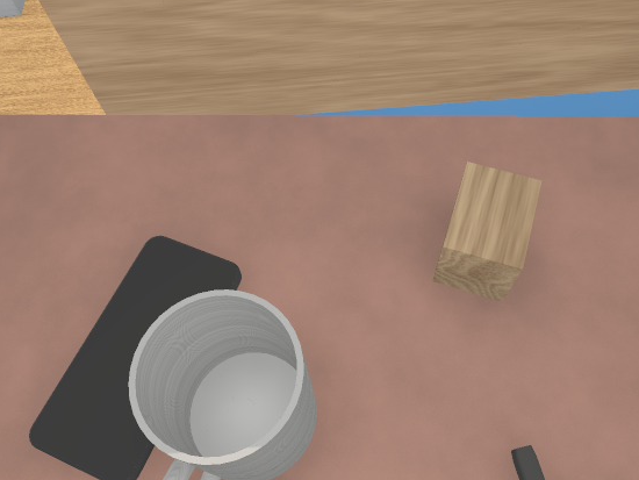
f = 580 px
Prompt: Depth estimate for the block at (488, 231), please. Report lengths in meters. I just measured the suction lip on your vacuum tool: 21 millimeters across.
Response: 0.337 m

